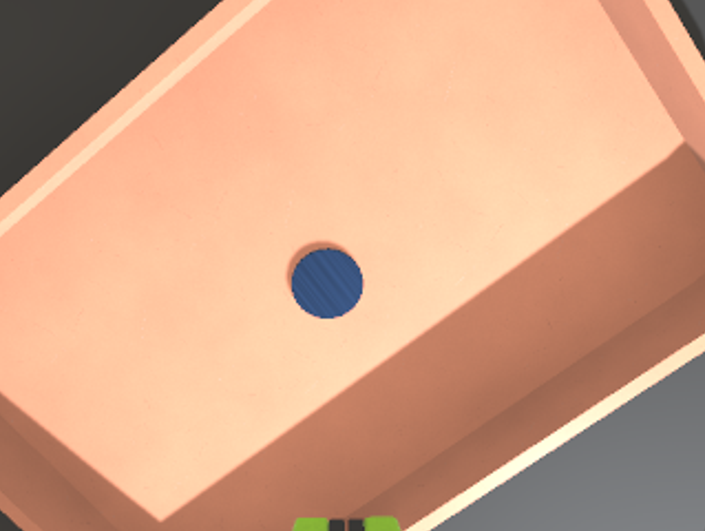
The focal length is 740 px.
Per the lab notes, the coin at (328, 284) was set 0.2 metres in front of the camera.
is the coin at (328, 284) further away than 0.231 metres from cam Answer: no
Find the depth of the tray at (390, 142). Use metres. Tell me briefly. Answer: The depth is 0.193 metres.
